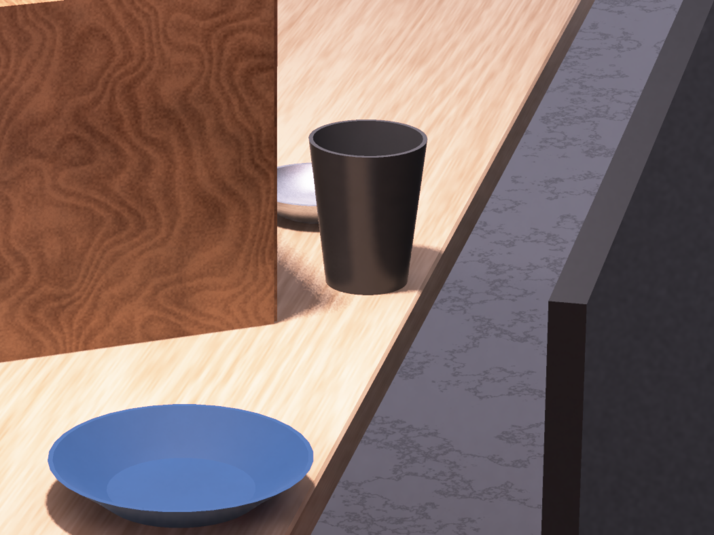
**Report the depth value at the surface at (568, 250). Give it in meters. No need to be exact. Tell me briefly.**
Looks like 4.6 metres.

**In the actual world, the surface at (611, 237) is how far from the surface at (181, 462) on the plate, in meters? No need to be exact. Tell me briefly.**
Just about 0.4 metres.

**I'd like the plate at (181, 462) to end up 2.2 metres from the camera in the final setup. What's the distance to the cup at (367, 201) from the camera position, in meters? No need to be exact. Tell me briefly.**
Close to 2.3 metres.

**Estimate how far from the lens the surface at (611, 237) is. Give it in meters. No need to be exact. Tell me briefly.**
Close to 1.9 metres.

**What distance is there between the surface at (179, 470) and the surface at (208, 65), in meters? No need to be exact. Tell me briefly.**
My estimate is 0.3 metres.

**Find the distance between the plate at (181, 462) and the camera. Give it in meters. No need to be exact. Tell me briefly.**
About 2.1 metres.

